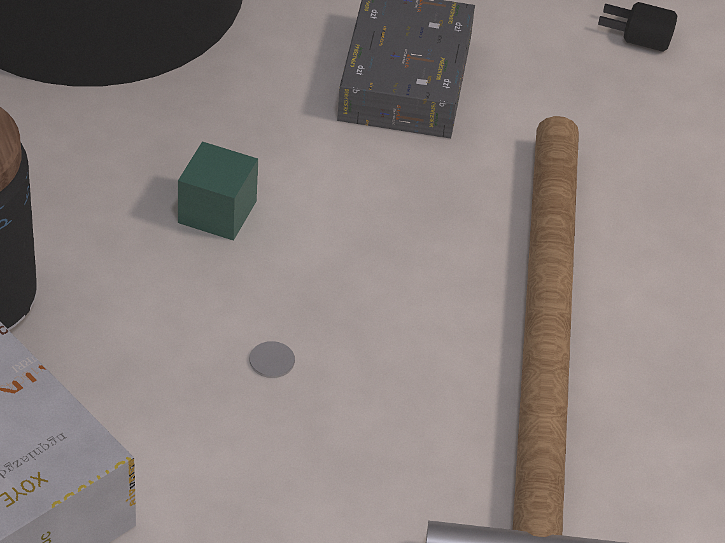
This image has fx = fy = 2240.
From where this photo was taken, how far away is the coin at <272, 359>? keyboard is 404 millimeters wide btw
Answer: 1201 millimeters
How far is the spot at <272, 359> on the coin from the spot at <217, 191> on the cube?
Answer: 104 millimeters
